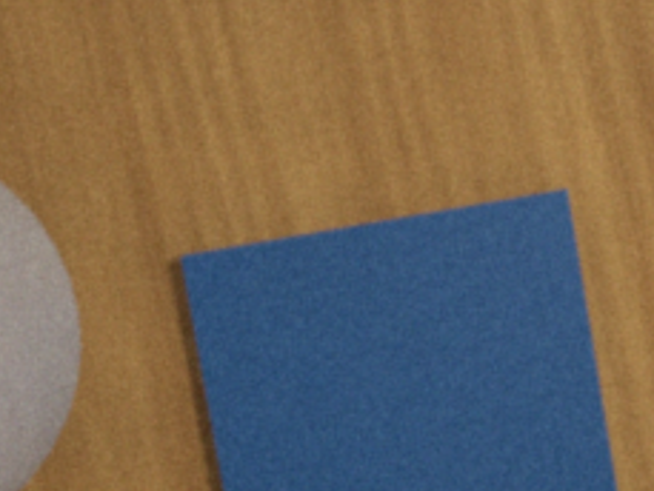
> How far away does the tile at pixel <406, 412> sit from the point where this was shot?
~205 mm
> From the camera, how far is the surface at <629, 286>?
~210 mm
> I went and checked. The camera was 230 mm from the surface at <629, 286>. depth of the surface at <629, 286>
230 mm
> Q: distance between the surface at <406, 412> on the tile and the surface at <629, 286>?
~49 mm
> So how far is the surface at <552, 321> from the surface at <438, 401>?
~26 mm
